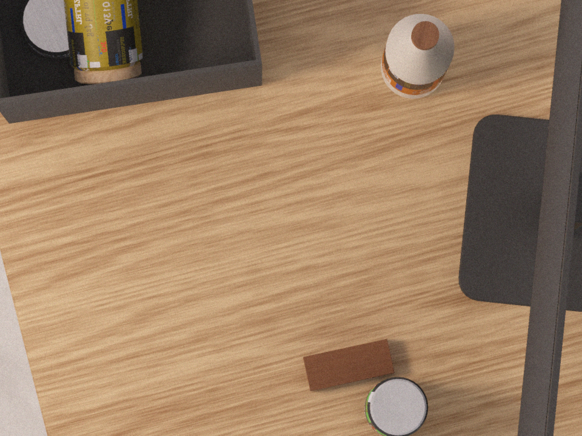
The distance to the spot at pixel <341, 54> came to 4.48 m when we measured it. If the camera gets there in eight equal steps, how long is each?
0.56 m
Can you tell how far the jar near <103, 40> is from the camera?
4.35 m
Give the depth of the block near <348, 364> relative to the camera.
4.42 m
